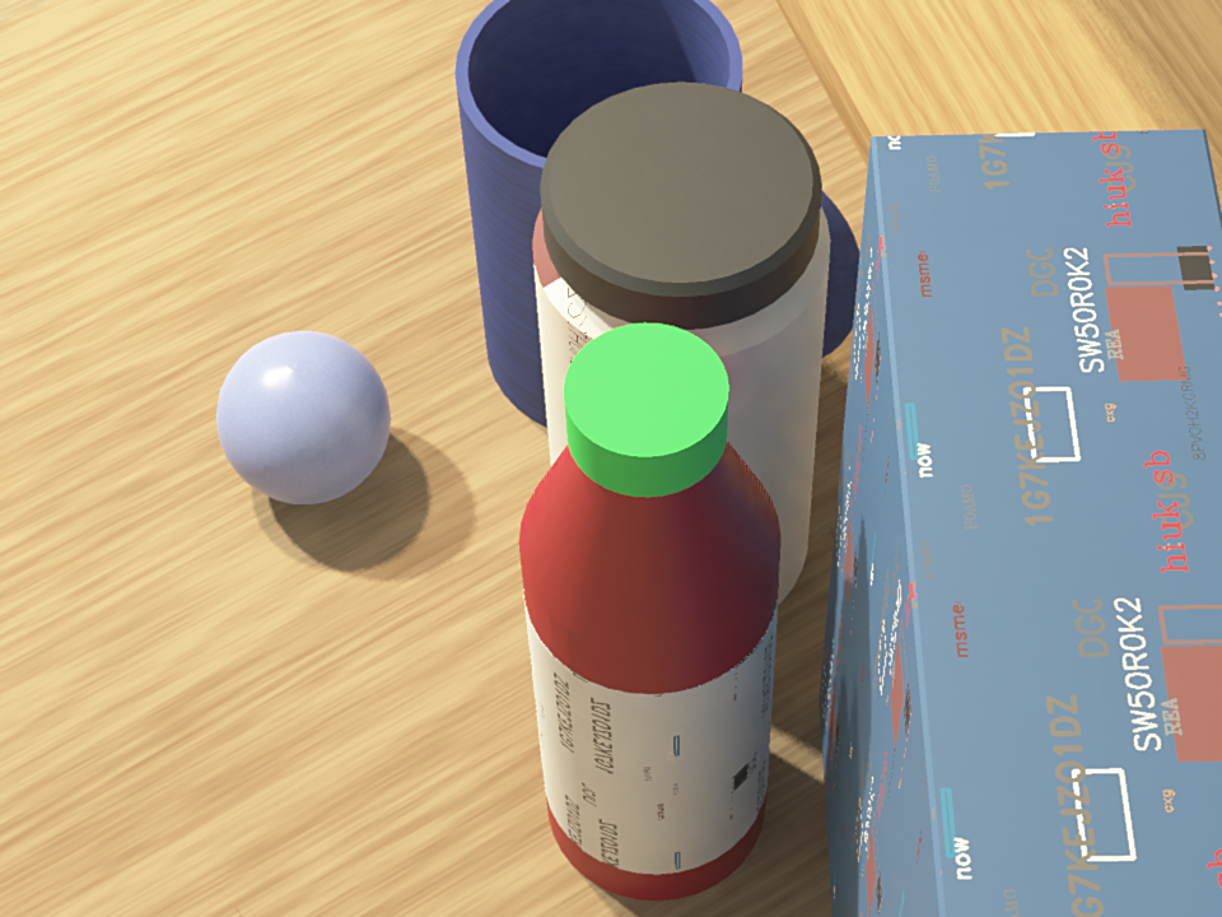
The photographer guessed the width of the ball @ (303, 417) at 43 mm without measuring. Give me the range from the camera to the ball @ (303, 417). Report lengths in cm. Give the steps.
Real span ~ 4.3 cm
Edges: (217, 417), (390, 417)
Apparent span = 390 - 217 = 173 px
Focal length ~ 2410 px
Distance = focal length * real span / apparent span = 2410 * 4.3 / 173 = 59.9 cm
